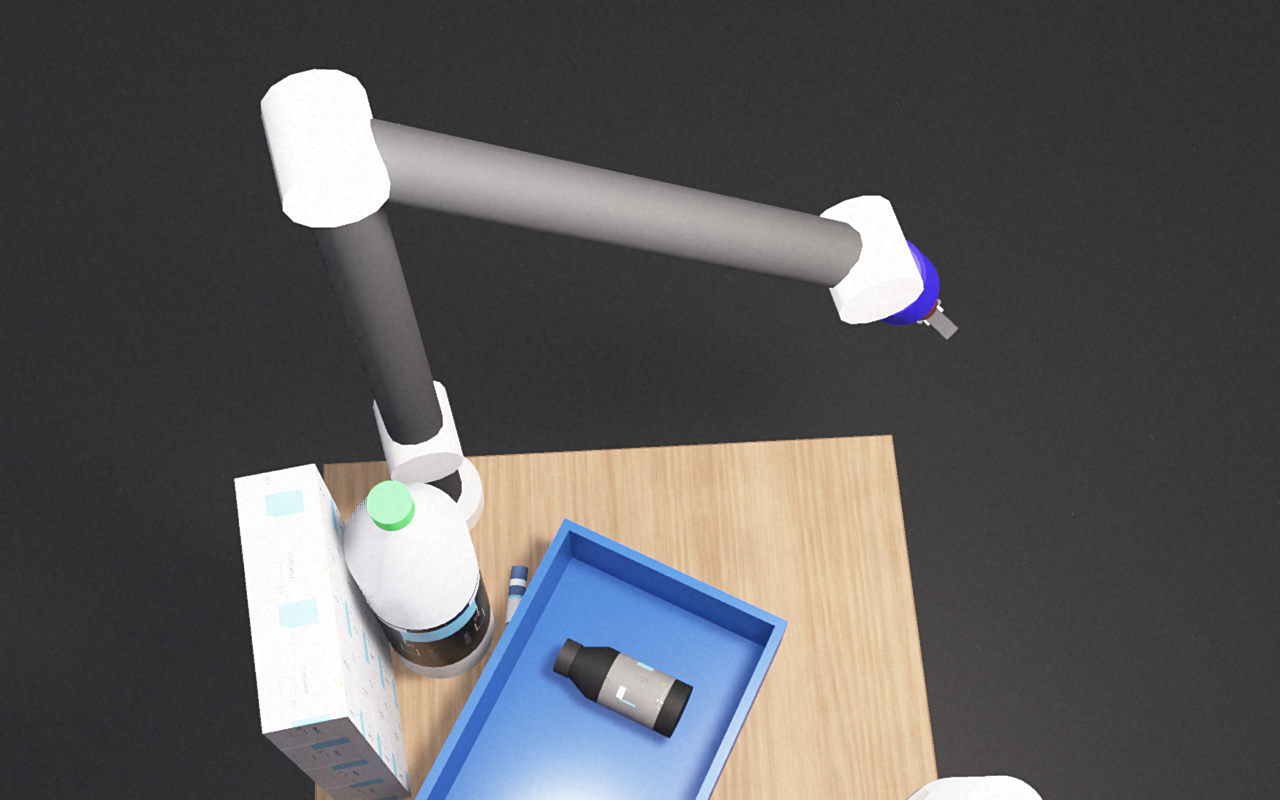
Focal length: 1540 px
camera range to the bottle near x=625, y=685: 123.2 centimeters
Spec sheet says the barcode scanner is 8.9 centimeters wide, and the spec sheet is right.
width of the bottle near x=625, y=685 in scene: 4.4 centimeters
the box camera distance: 98 centimeters
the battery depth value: 129.9 centimeters
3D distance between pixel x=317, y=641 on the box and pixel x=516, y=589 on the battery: 33.5 centimeters
